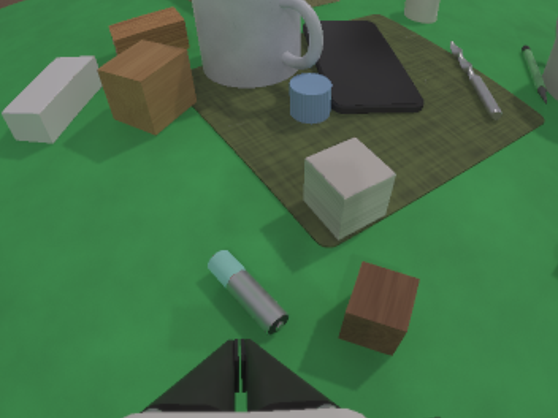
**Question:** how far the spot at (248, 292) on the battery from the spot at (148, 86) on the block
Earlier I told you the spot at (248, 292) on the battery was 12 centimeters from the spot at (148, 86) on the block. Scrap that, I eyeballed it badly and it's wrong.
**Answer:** 16.2 centimeters.

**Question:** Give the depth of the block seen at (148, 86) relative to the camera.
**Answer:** 27.6 centimeters.

